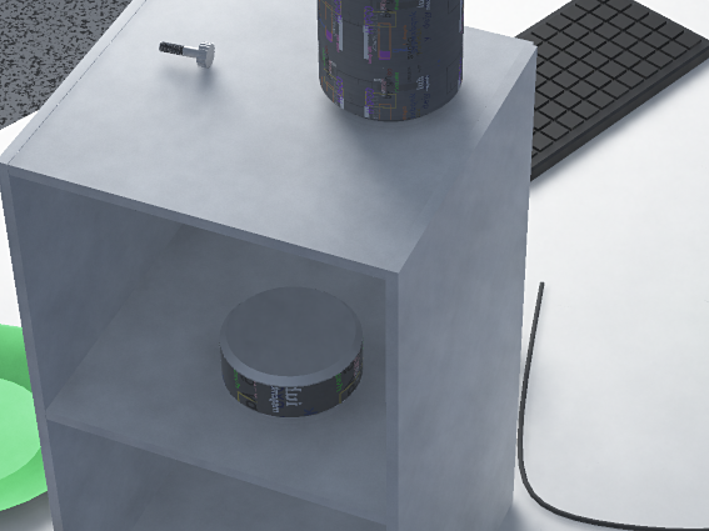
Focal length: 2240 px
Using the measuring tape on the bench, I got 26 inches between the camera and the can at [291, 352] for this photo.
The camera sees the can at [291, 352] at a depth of 26 inches.
